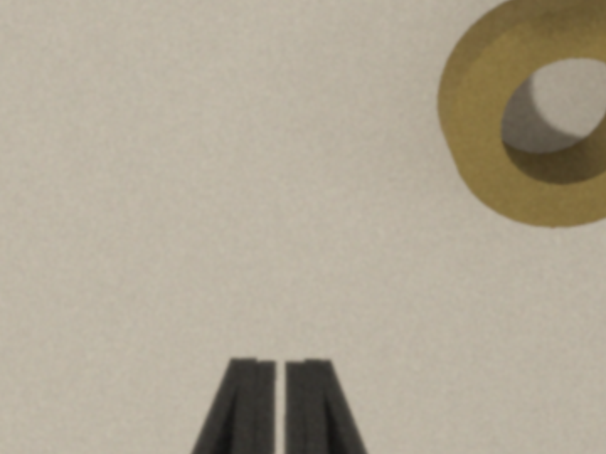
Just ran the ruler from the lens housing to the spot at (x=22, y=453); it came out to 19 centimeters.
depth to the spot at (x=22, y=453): 19 centimeters.
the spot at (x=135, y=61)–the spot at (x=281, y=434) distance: 9.4 centimeters.
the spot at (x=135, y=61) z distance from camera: 14.1 centimeters.
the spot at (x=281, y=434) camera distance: 18.6 centimeters.
